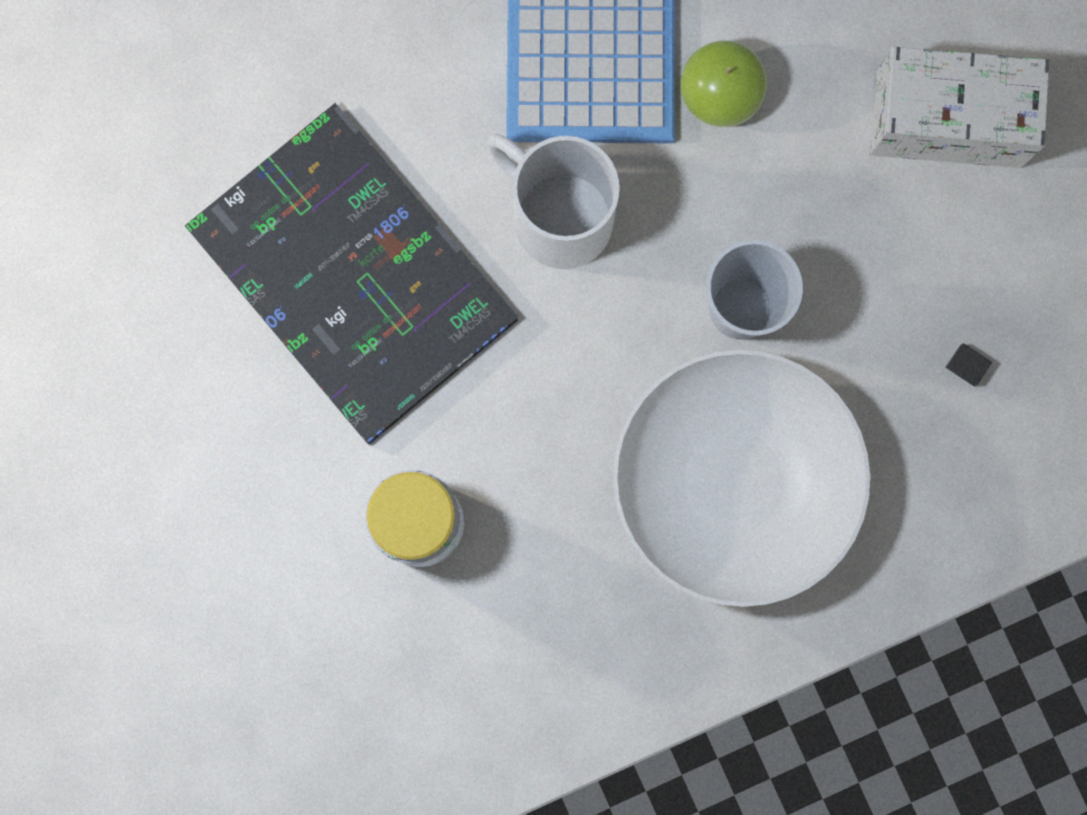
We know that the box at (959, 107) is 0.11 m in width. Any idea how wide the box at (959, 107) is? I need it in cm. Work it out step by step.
Real size ≈ 11.0 cm (as stated)
So the width is 11.0 cm.
